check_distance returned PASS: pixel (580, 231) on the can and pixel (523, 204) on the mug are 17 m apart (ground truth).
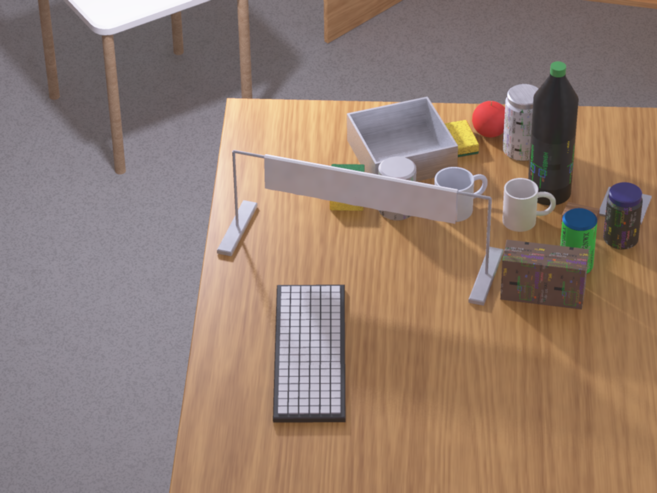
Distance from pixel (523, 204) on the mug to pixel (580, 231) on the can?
It looks closer to 17 centimetres, so I'd double-check that 17 m.
